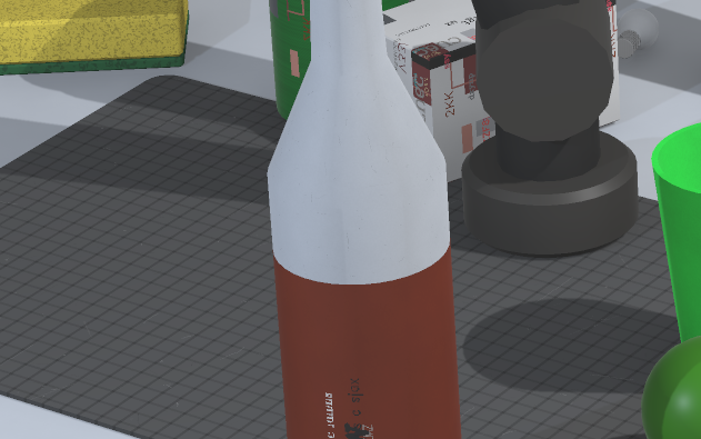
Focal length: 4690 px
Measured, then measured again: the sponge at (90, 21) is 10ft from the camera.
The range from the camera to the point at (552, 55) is 8.9ft.
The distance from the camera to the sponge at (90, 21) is 10ft.
